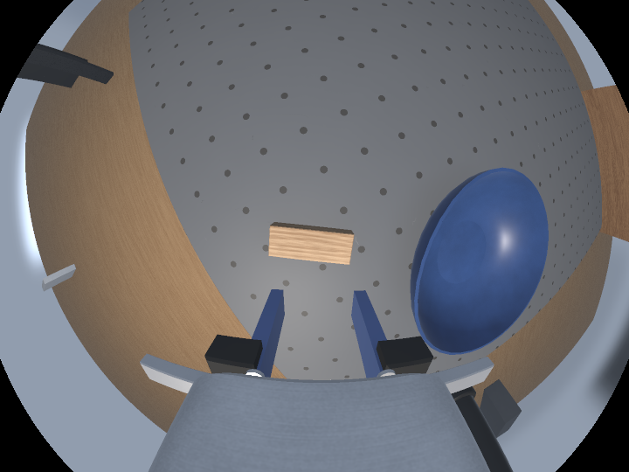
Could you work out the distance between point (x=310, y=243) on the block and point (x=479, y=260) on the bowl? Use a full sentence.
The direct distance between point (x=310, y=243) on the block and point (x=479, y=260) on the bowl works out to 20.8 cm.
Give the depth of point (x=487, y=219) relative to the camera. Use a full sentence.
The range from the camera to point (x=487, y=219) is 18.7 cm.
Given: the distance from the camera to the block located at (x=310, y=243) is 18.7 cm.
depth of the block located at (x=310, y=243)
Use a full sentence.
The block located at (x=310, y=243) has a depth from the camera of 18.7 cm.
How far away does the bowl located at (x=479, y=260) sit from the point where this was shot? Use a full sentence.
The range from the camera to the bowl located at (x=479, y=260) is 20.2 cm.
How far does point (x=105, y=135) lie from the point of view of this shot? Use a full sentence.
In camera coordinates, point (x=105, y=135) has a depth of 86.1 cm.
